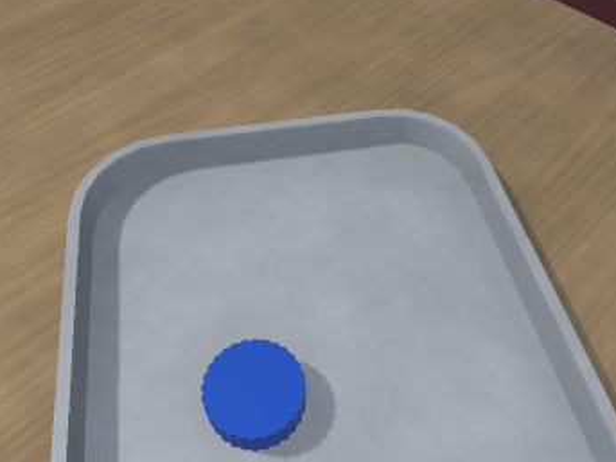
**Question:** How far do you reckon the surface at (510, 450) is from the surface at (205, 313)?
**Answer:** 13.7 cm.

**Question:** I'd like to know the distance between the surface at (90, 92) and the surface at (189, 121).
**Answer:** 6.6 cm.

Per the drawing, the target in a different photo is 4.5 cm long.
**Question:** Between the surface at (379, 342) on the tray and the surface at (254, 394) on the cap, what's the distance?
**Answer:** 6.1 cm.

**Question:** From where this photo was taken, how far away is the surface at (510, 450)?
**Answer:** 21.3 cm.

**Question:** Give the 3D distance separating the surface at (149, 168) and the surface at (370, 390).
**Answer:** 16.1 cm.

